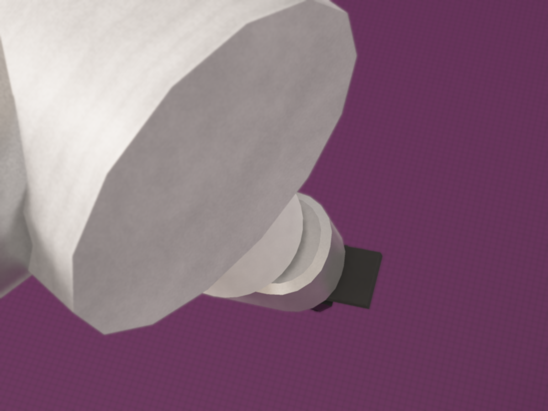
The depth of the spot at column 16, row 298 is 1567 mm.
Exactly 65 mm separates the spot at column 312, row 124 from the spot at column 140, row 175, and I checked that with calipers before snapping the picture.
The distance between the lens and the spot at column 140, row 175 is 215 mm.
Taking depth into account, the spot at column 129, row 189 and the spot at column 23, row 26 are 39 mm apart.
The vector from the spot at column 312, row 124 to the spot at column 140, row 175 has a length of 65 mm.
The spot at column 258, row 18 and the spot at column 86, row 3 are 34 mm apart.
